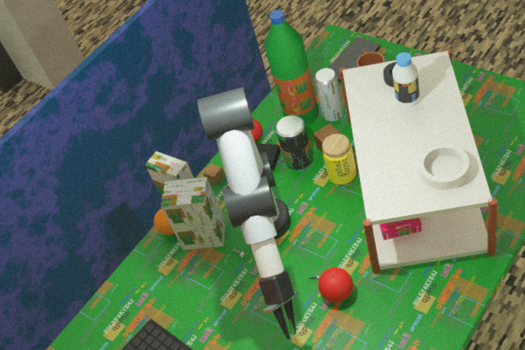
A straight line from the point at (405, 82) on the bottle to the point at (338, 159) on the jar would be 0.23 meters long.
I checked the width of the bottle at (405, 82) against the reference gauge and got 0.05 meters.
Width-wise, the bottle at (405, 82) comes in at 0.05 meters.
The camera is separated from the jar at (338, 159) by 1.71 meters.
